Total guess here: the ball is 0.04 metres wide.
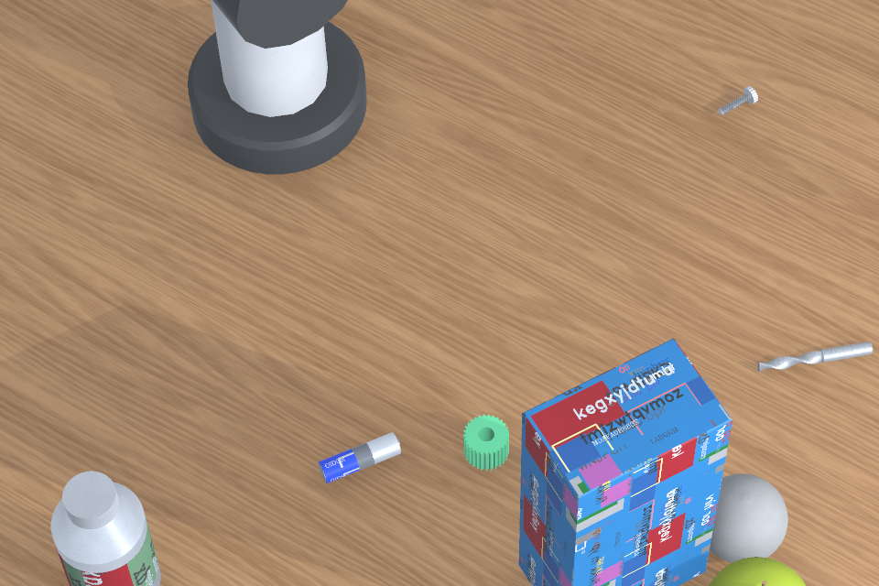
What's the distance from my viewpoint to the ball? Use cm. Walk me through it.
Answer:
True size ≈ 4.3 cm
Edges: (716, 514), (787, 526)
Size in pixels = √((787 - 716)² + (526 - 514)²) = 72 px
Focal length ≈ 2310 px
Depth = focal length × true size / size in pixels = 2310 × 4.3 / 72 = 138.0 cm
